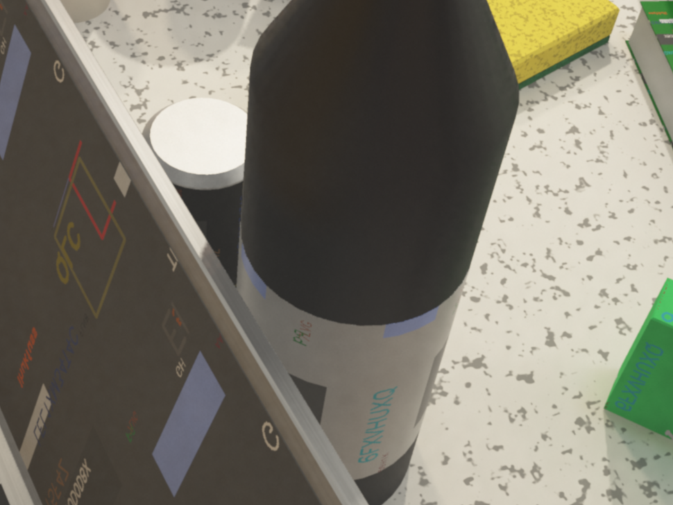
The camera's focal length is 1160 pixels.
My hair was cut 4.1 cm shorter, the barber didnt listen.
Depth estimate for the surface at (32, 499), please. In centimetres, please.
50.8
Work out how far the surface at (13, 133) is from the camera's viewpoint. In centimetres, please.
48
